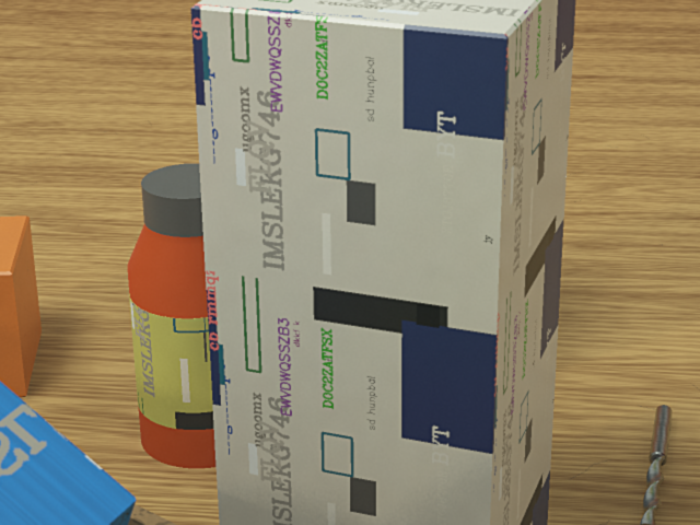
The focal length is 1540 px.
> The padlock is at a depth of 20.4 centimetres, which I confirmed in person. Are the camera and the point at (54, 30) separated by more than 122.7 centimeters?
No.
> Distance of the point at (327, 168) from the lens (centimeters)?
34.6 centimeters.
